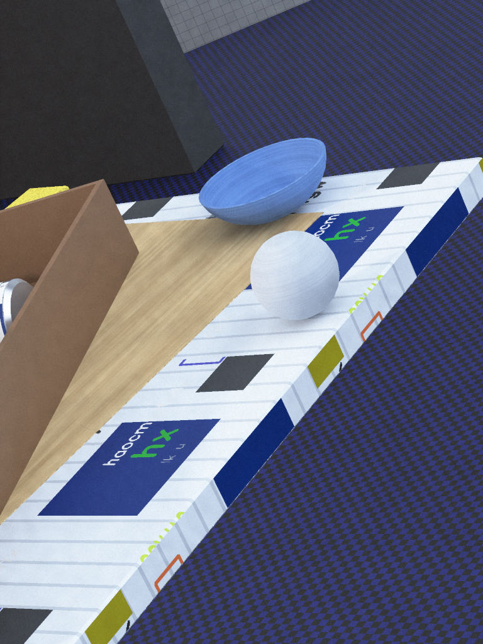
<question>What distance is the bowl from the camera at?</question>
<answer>1.81 m.</answer>
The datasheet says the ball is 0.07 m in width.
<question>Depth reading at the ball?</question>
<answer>1.62 m.</answer>
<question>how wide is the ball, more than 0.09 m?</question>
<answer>No.</answer>
